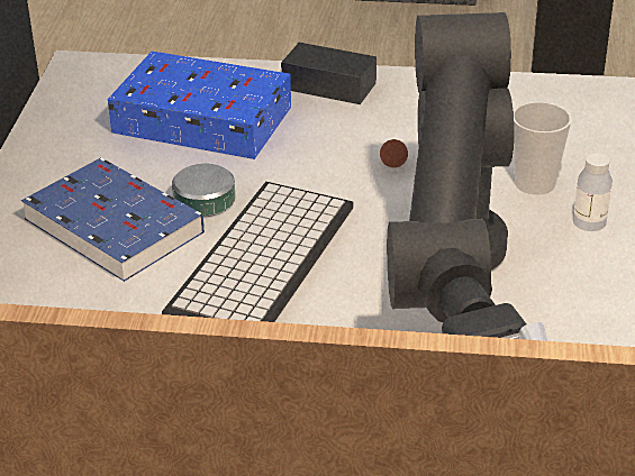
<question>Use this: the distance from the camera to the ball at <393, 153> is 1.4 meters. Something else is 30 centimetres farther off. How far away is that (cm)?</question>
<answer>170 centimetres</answer>
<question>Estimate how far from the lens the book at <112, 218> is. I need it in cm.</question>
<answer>~131.5 centimetres</answer>
